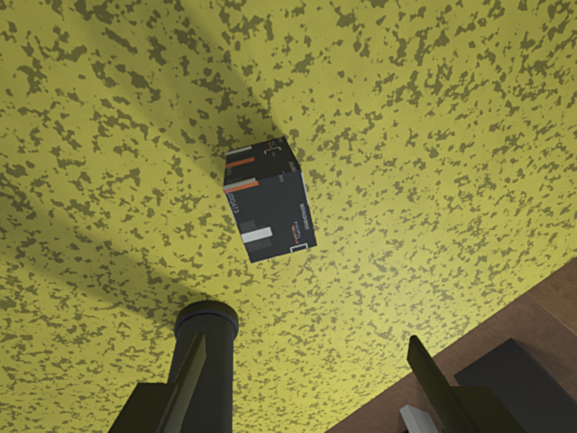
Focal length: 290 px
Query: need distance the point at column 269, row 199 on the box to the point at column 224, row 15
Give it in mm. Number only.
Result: 164
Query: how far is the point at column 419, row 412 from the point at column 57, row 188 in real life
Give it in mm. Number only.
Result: 2886
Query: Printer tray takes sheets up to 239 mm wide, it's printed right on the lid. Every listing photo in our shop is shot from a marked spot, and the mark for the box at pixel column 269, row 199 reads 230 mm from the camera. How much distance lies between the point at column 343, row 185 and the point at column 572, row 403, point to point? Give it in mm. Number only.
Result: 2282
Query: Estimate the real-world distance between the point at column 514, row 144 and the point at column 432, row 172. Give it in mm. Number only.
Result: 103
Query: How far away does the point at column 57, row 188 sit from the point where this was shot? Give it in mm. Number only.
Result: 297
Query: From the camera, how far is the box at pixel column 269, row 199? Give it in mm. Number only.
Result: 230
